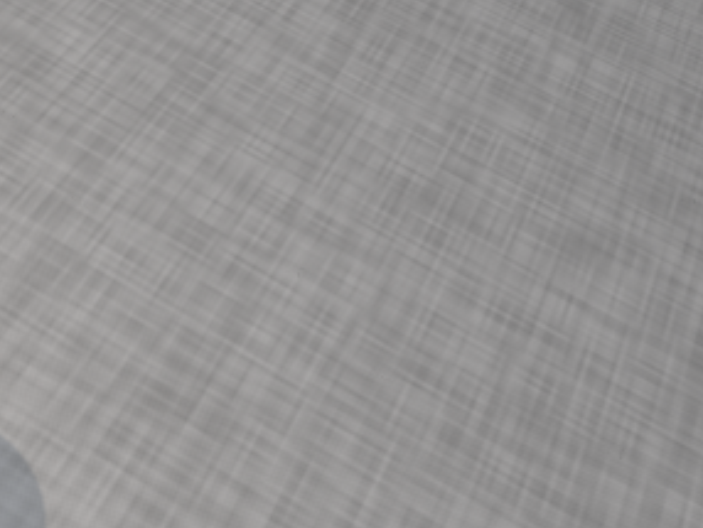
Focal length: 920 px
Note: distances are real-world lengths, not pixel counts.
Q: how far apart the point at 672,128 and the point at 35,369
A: roughly 35.6 cm
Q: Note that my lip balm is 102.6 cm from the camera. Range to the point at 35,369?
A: roughly 35.4 cm
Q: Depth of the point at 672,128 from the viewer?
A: roughly 51.9 cm
